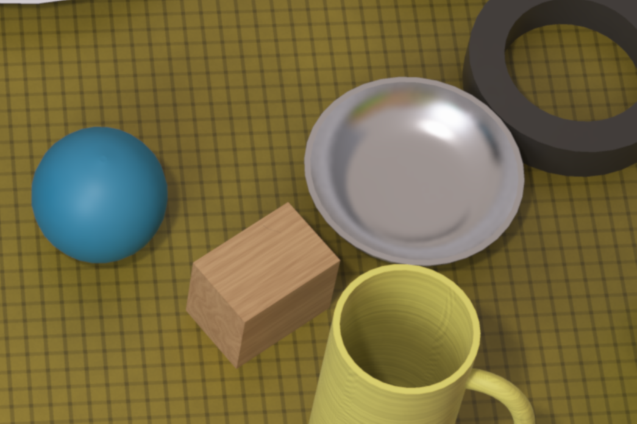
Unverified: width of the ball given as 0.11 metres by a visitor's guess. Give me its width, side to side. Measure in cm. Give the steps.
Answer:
Depth ~ 160.5 cm
Endpoints: (32, 194), (167, 194)
Size in pixels = 167 - 32 = 135 px
Focal length ~ 3310 px
Actual size = depth * size in pixels / focal length = 160.5 * 135 / 3310 = 6.5 cm
